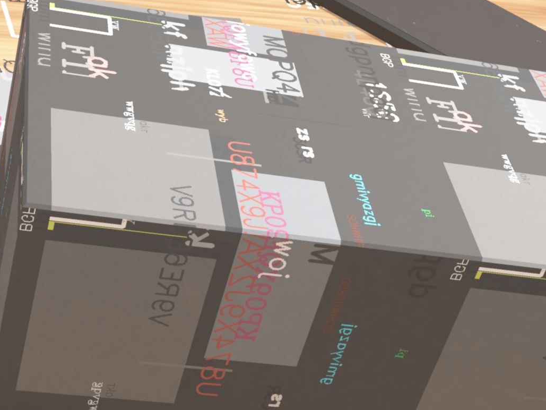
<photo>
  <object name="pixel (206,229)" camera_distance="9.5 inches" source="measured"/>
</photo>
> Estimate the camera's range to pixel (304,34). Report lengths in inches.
12.3 inches.
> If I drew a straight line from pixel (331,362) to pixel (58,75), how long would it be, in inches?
Straight line: 3.2 inches.
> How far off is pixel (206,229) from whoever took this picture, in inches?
It's 9.5 inches, as stated.
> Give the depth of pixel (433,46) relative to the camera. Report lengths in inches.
The depth is 17 inches.
